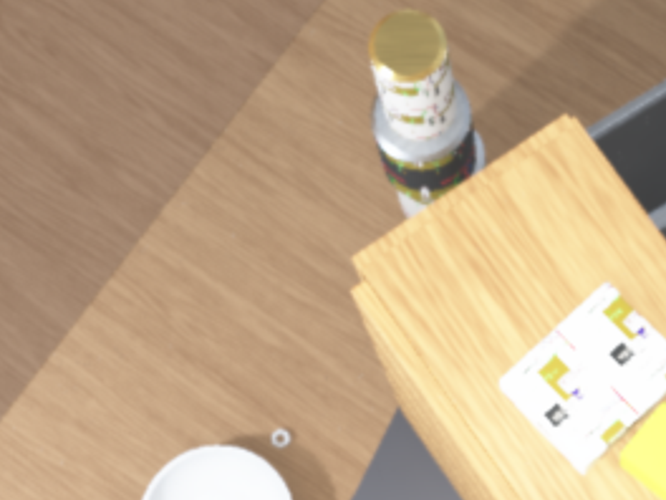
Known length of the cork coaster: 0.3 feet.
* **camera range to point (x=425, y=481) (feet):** 6
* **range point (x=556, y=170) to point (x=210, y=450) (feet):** 1.6
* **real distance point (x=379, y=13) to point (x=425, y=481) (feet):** 1.3
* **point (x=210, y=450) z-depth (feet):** 5.9
